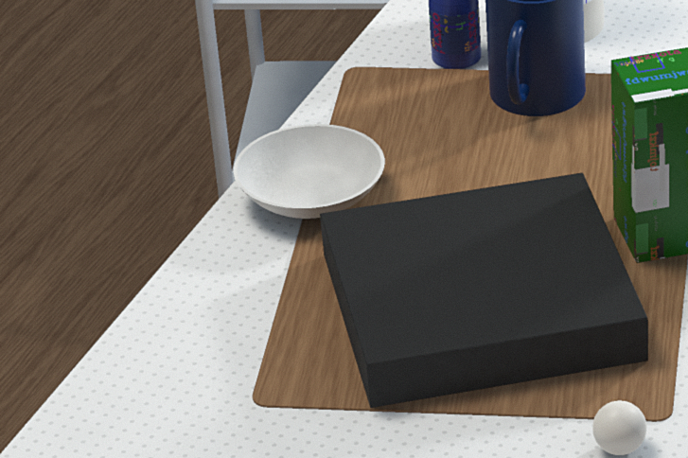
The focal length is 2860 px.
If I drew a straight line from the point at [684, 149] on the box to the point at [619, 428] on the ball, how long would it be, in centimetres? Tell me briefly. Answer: Roughly 27 cm in a straight line.
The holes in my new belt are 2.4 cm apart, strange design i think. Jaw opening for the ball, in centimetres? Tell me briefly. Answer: I'd put it at 4 cm.
